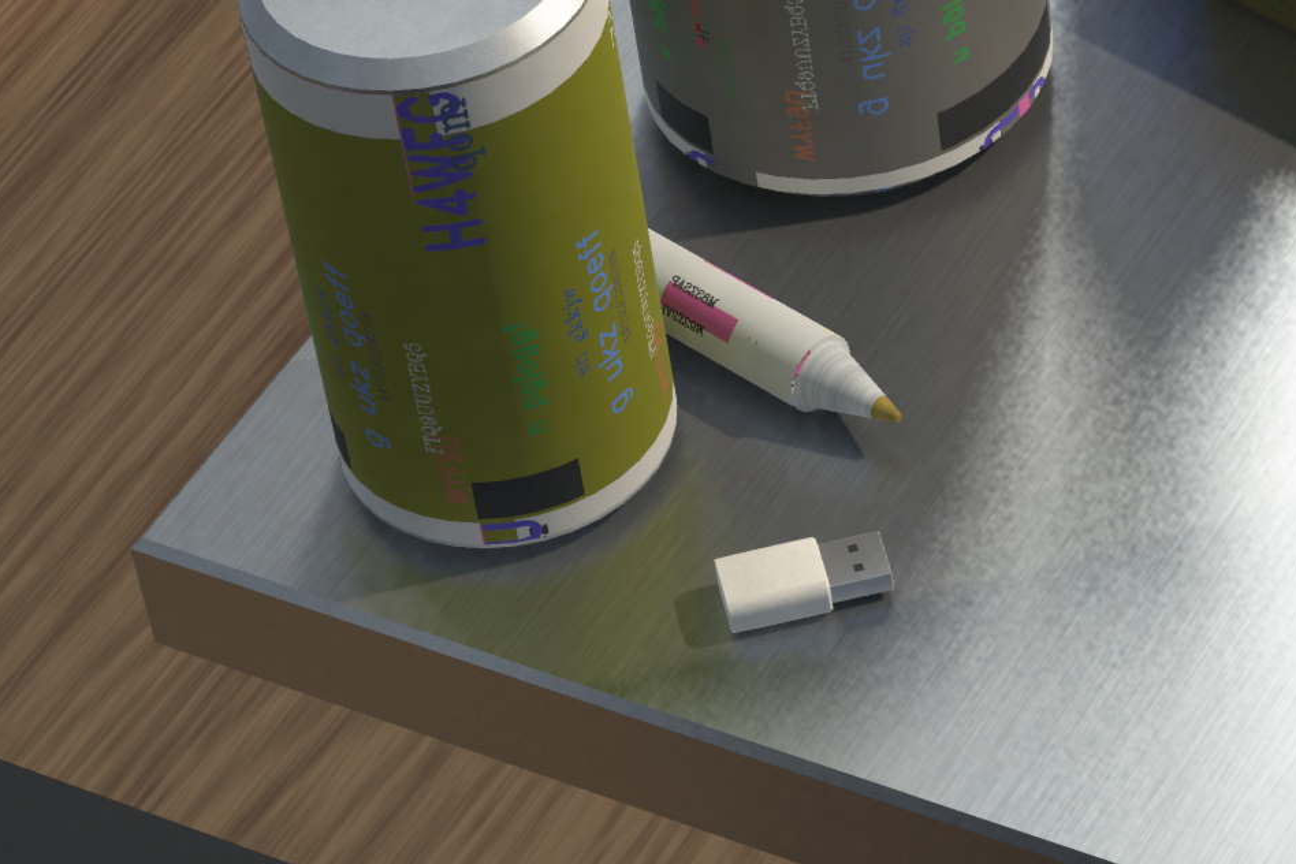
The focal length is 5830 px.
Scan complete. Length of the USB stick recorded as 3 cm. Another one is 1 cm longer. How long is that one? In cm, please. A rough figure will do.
4 cm.
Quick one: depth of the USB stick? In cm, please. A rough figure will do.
102 cm.
